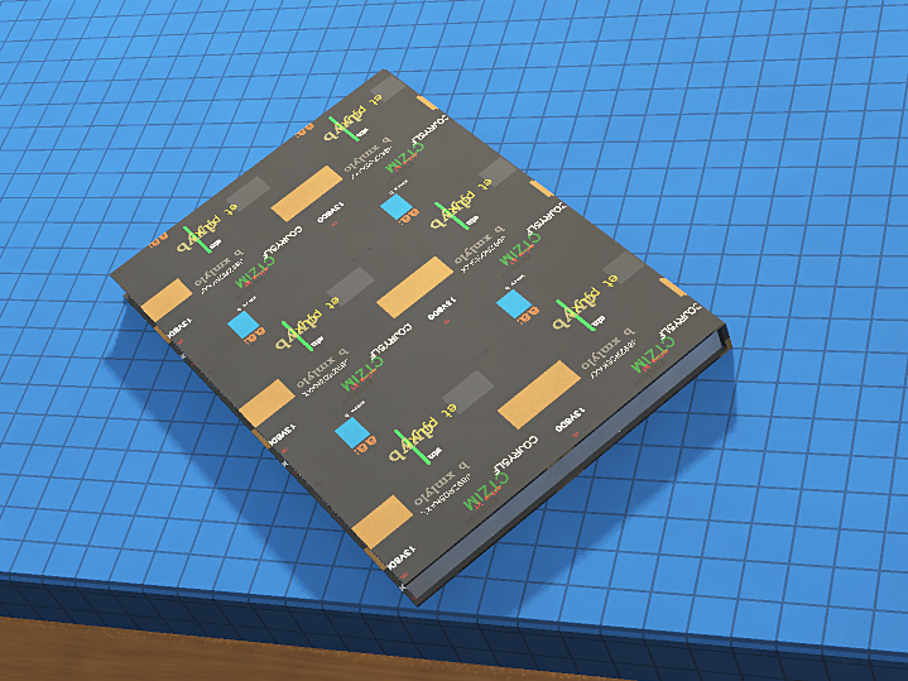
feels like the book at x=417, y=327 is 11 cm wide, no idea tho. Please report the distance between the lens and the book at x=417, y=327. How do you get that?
Actual size ≈ 12.8 cm
Opposite edges: (271, 451), (547, 190)
Size in the image = √((547 − 271)² + (451 − 190)²) = 380 px
Focal length ≈ 1980 px
Distance = focal length × actual size / size in the image = 1980 × 12.8 / 380 = 66.7 cm
